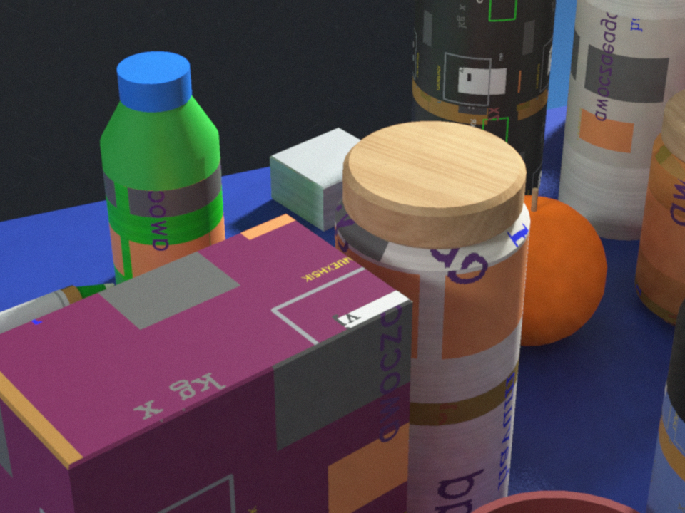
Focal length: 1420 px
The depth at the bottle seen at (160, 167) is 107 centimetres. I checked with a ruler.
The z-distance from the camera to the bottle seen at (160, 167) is 107 centimetres.
